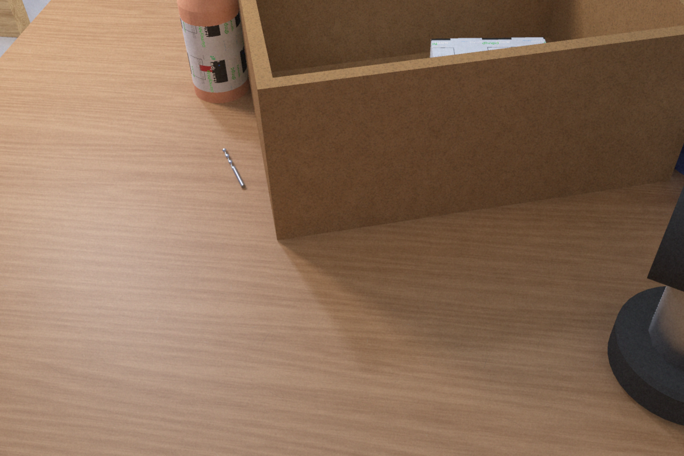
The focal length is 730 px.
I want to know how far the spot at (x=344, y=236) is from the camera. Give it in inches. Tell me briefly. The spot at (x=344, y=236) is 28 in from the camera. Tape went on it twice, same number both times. Depth: 28 in.
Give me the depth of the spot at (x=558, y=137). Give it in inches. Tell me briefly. 26.9 in.
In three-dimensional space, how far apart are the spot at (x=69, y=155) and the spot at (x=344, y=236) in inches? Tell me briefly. I get 13.2 in.
